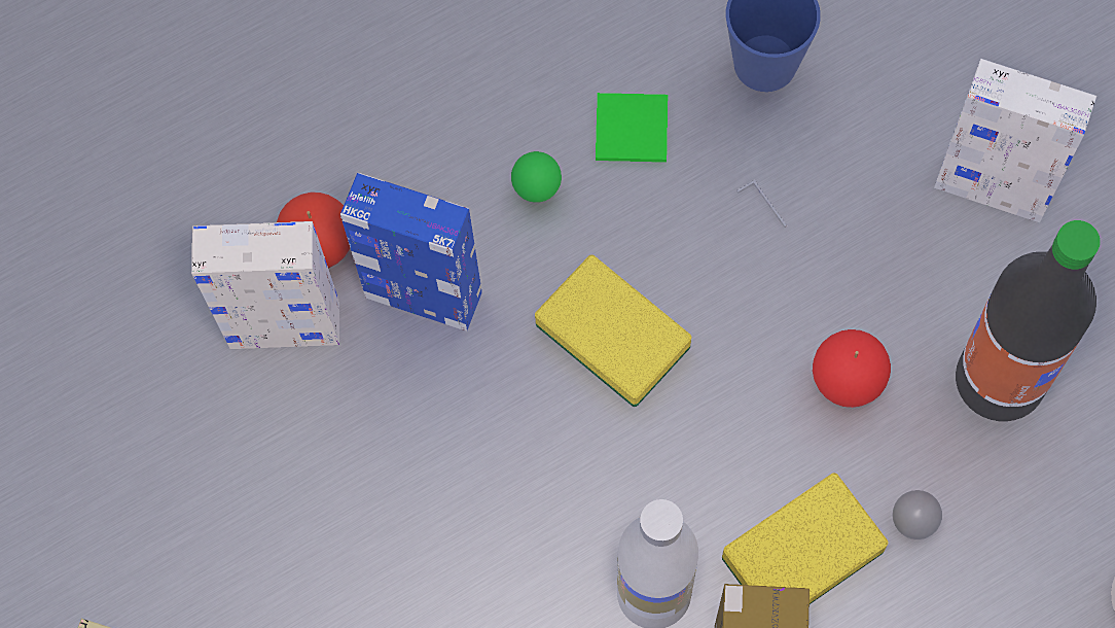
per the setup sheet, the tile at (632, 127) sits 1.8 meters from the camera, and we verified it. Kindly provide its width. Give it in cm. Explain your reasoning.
Distance from the camera = 180.0 cm (given)
Edges: (597, 126), (667, 128)
Apparent size = √((667 − 597)² + (128 − 126)²) = 70 px
Focal length ≈ 2120 px
True size = distance from the camera × apparent size ÷ focal length = 180.0 × 70 ÷ 2120 = 5.9 cm
